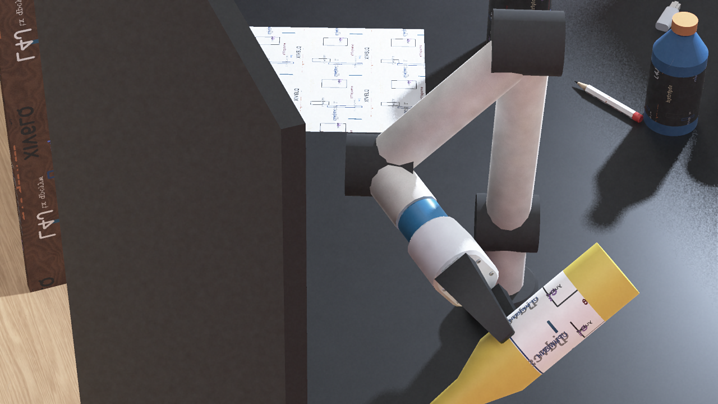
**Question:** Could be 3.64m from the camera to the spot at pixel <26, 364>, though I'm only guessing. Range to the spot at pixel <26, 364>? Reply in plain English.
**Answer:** 3.16m, roughly.

